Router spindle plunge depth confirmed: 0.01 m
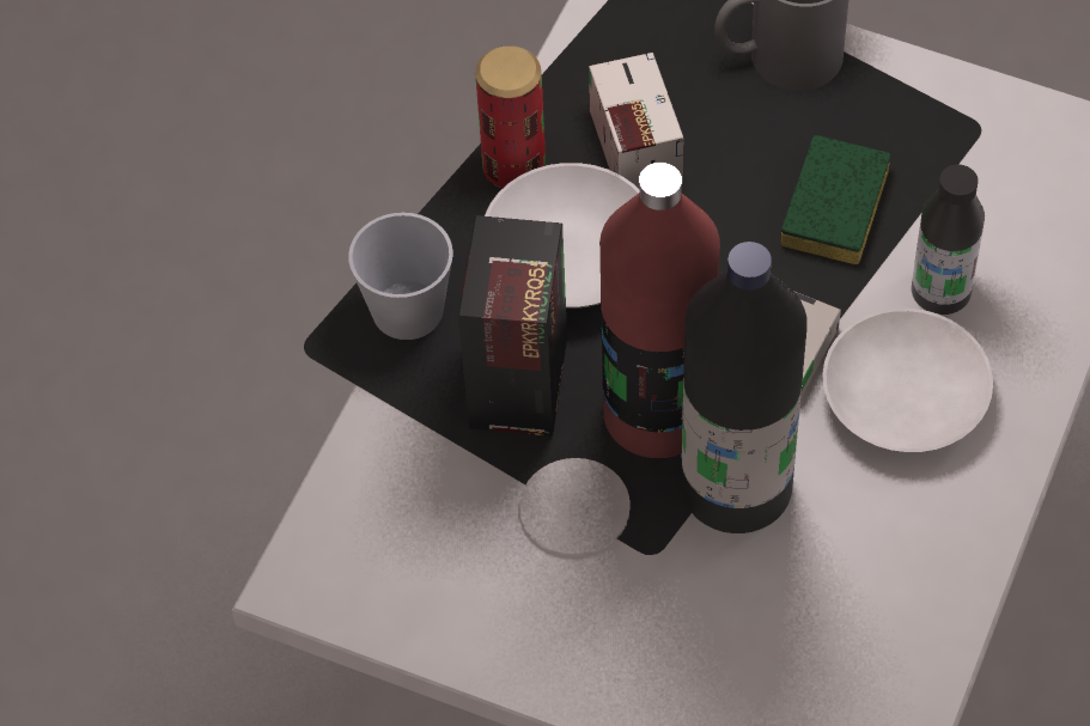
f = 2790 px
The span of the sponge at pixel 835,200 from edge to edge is 0.07 m.
